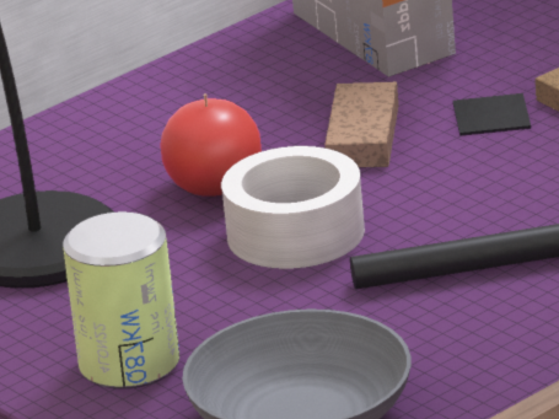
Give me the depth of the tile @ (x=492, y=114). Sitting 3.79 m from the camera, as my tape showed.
3.79 m
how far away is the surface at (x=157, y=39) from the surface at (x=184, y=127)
0.61 m
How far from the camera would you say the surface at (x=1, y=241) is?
3.62 m
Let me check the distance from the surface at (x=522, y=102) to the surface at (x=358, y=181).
0.29 m
